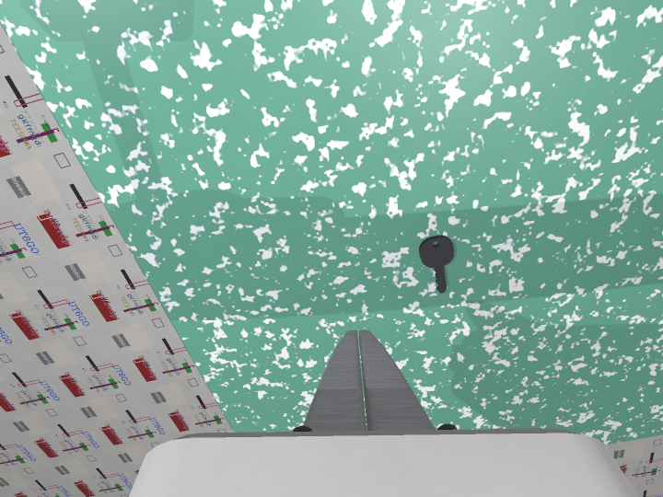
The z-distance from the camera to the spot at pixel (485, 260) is 250 mm.
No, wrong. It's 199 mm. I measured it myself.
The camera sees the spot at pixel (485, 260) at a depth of 199 mm.
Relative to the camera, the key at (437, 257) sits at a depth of 194 mm.
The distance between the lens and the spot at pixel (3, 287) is 790 mm.
